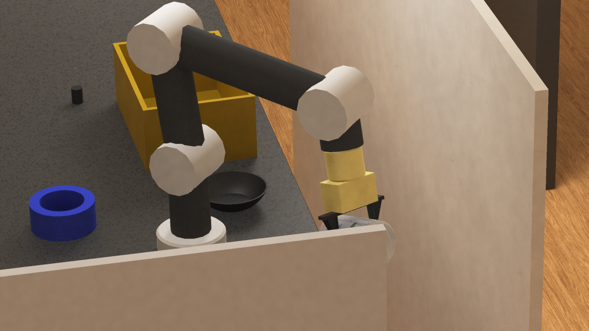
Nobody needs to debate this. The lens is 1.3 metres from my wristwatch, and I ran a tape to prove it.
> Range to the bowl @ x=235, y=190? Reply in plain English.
Its depth is about 3.94 metres.
